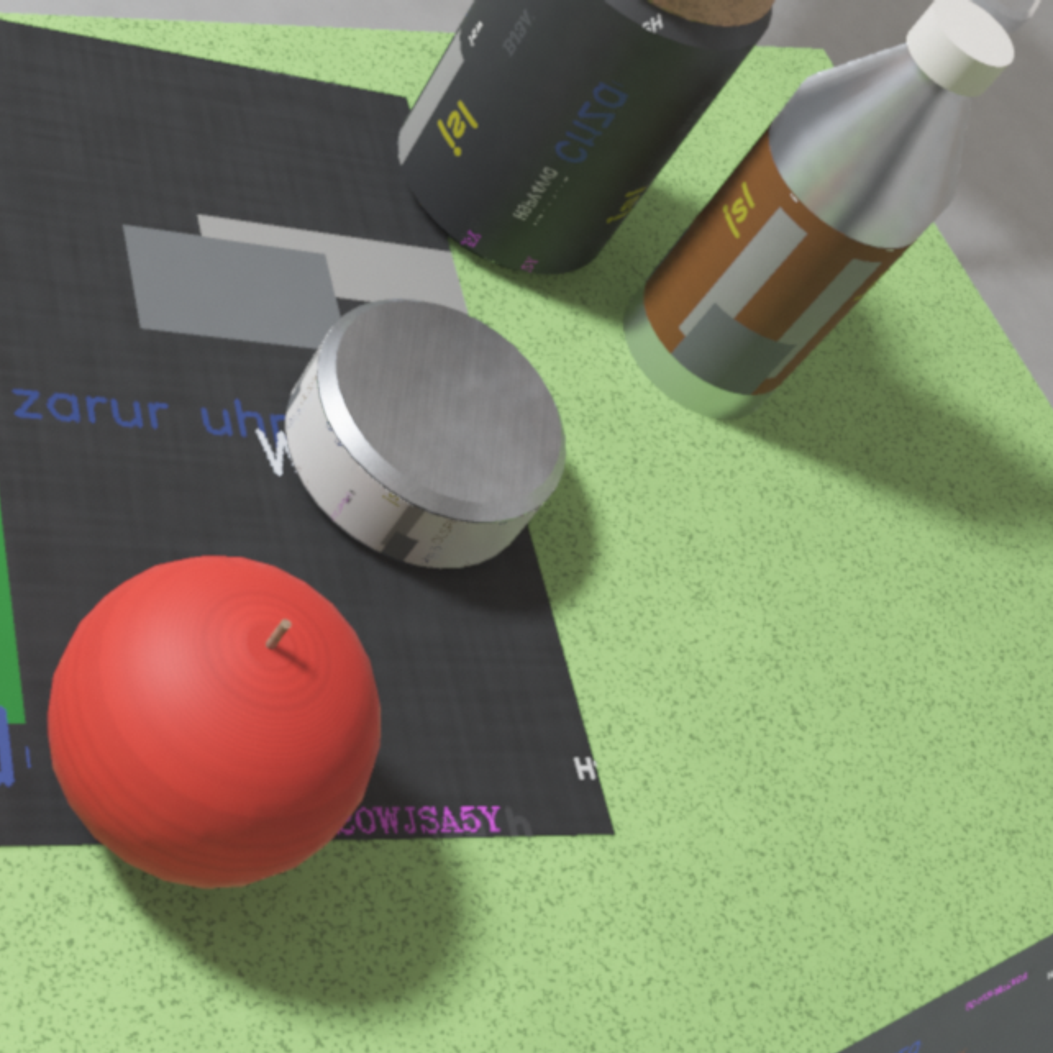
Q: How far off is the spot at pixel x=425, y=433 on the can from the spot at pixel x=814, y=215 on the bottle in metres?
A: 0.152 m
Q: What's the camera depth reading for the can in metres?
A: 0.543 m
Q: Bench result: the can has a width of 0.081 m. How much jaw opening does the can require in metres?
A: 0.081 m
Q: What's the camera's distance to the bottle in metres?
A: 0.582 m
